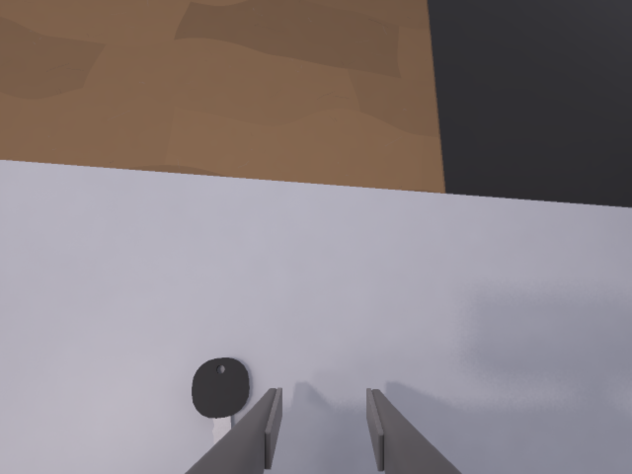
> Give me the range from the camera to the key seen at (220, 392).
approximately 17.7 centimeters
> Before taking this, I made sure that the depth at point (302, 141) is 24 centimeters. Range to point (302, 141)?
24 centimeters
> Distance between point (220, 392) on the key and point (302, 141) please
approximately 15.5 centimeters
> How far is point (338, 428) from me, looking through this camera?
approximately 18 centimeters
